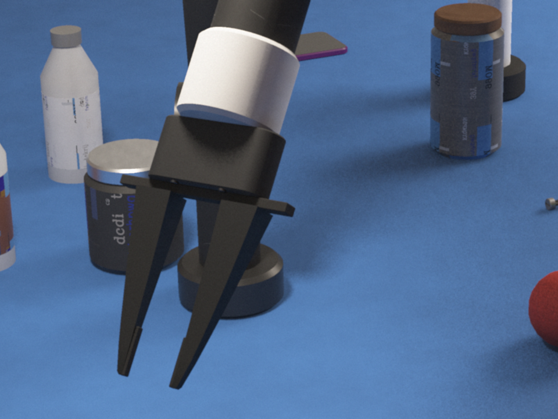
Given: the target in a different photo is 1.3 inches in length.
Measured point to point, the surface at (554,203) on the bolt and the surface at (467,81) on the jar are 6.6 inches apart.
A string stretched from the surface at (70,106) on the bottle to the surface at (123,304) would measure 27.5 inches.
